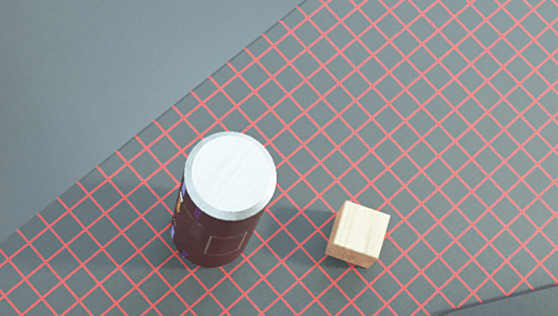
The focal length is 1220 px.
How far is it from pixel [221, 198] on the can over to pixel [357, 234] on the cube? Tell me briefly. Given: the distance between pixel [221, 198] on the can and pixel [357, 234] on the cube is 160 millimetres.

From what you told me, 160 millimetres.

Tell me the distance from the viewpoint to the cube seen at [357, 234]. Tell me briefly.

893 millimetres.

